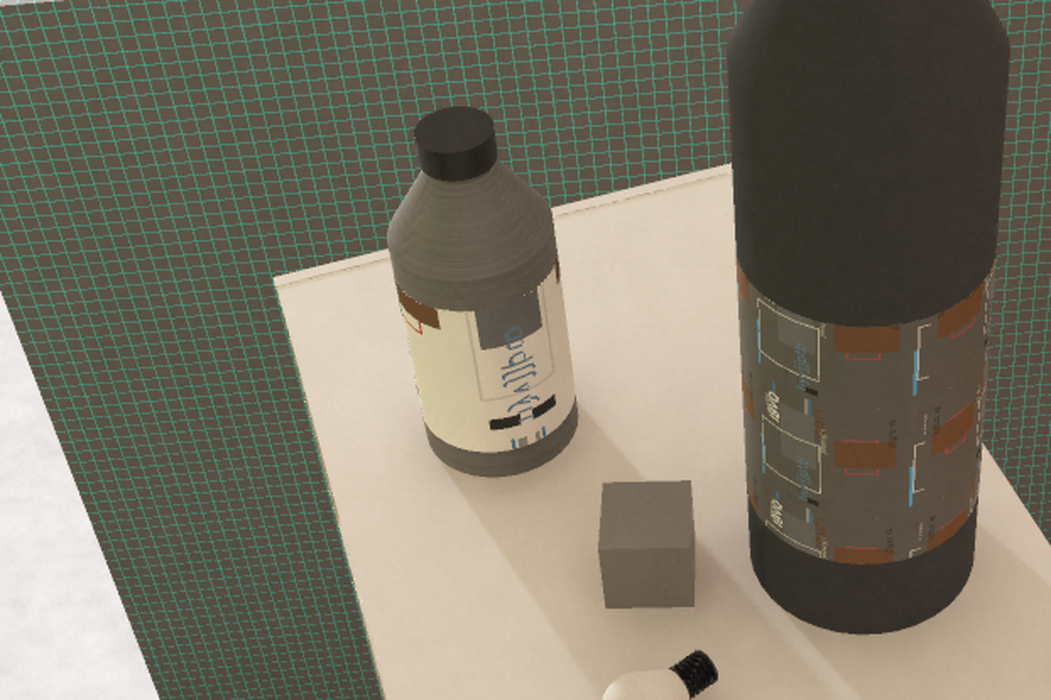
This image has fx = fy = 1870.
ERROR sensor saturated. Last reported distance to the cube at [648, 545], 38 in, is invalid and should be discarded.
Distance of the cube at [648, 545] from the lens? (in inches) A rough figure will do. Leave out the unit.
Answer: 27
